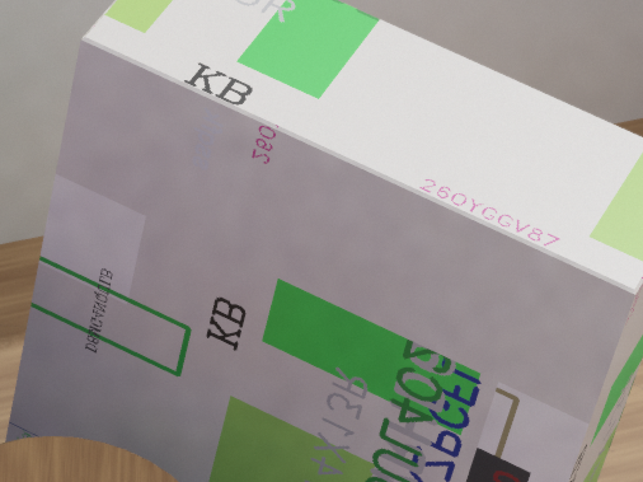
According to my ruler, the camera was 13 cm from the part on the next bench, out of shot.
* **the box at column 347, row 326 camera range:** 94.6 cm.
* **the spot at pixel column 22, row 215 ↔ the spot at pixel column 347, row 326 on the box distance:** 24.3 cm.
